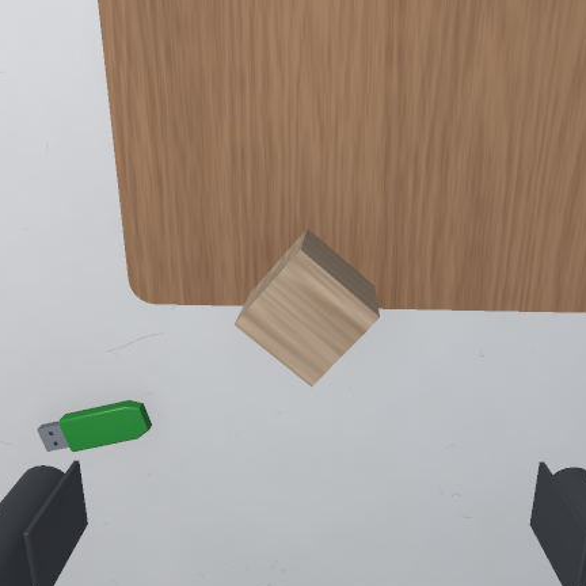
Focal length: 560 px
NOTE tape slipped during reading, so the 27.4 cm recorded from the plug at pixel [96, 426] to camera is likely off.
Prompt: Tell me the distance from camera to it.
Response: 25.1 cm

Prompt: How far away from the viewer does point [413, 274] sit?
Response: 22.4 cm

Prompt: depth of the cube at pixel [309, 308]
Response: 19.4 cm

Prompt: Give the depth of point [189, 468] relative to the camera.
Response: 26.3 cm

